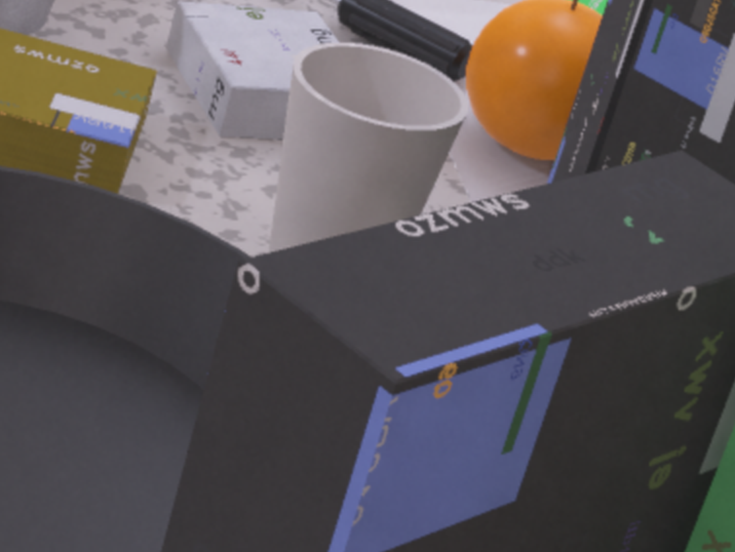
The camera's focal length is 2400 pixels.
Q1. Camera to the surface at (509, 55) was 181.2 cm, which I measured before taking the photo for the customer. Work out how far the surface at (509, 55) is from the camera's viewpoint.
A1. From what you told me, 181.2 cm.

